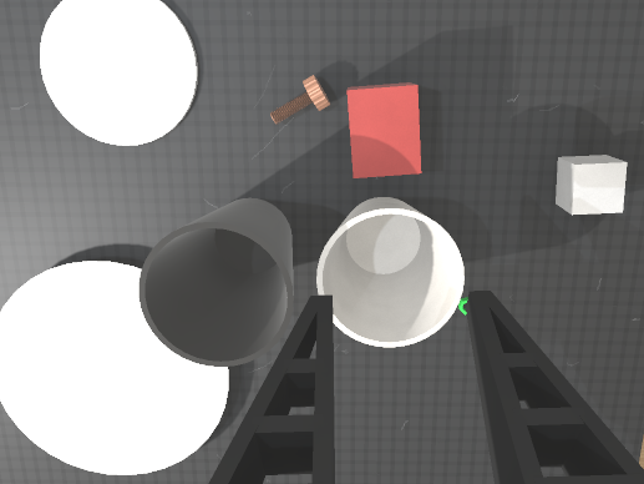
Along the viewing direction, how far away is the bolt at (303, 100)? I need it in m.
0.34 metres
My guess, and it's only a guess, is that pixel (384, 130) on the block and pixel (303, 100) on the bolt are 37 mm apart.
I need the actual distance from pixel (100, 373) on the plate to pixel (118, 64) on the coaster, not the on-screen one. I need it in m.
0.203 metres
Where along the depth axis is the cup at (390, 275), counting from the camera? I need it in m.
0.375 metres
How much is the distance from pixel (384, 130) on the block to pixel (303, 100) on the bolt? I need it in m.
0.058 metres
